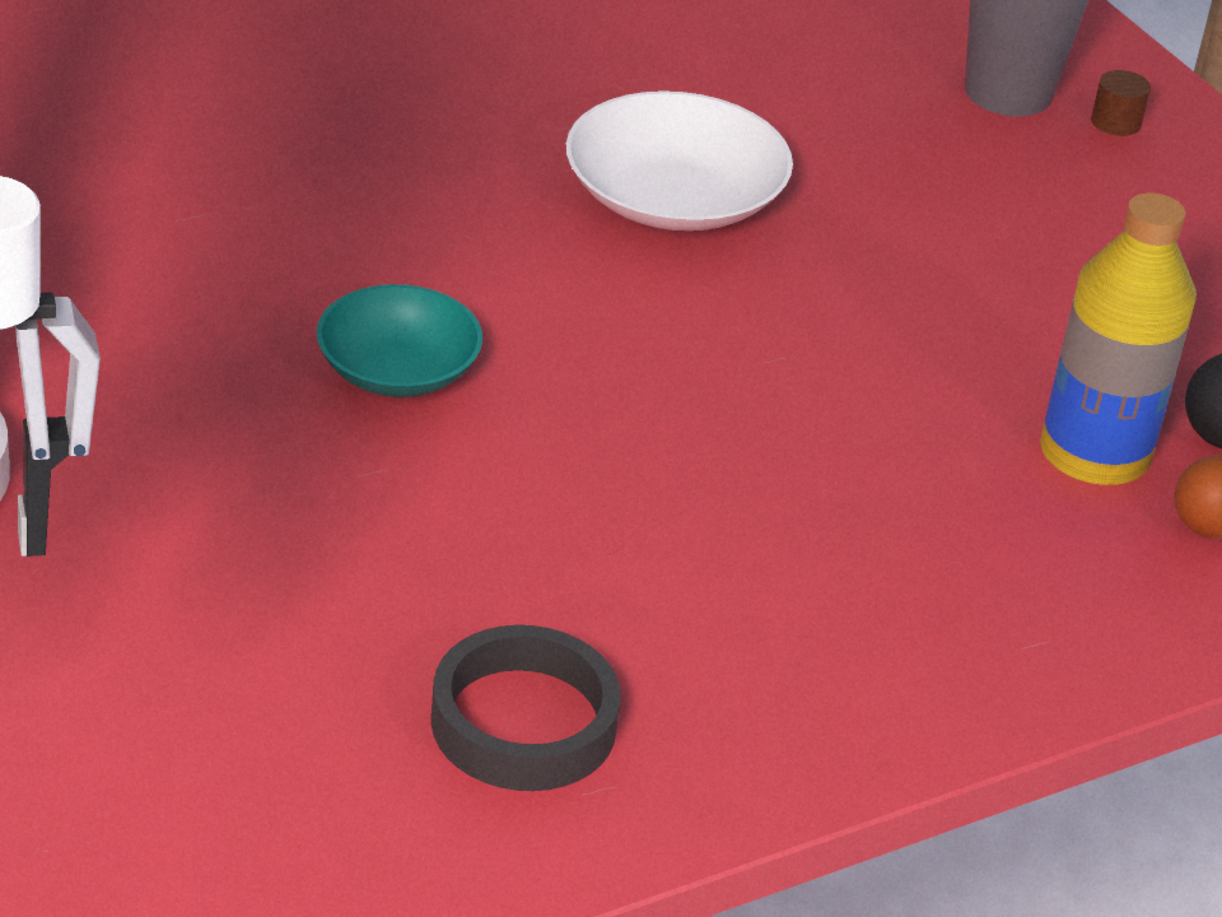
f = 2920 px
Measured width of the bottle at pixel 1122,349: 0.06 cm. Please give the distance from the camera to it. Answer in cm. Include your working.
0.06 cm can't be right, so I'll go by the picture.
True size ~ 6.2 cm
Opposite edges: (1068, 324), (1181, 352)
Apparent size = sqrt((1181 - 1068)**2 + (352 - 324)**2) = 116 px
Depth = focal length * true size / apparent size = 2920 * 6.2 / 116 = 156.1 cm
